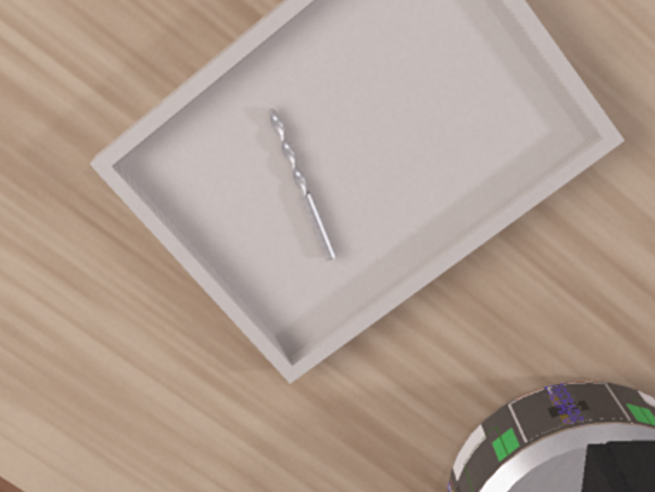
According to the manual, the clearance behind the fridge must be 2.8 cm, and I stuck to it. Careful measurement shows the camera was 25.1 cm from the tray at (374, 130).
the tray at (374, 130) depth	25.1 cm.
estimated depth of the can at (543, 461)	25.6 cm.
